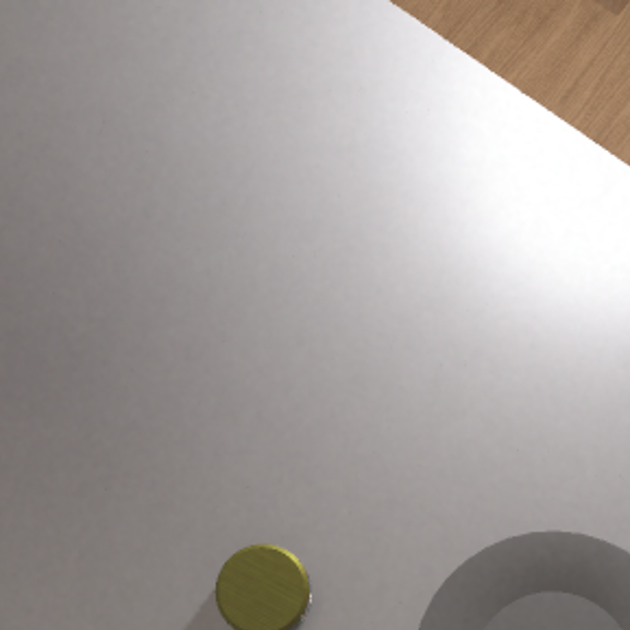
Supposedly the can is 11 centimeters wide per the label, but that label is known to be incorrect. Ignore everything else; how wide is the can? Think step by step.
Depth: about 143.1 cm
Edge pixels: (230, 558), (298, 626)
Span in pixels = sqrt((298 - 230)^2 + (626 - 558)^2) = 96 px
Focal length: about 1600 px
Real span = depth * span in pixels / focal length = 143.1 * 96 / 1600 = 8.6 cm
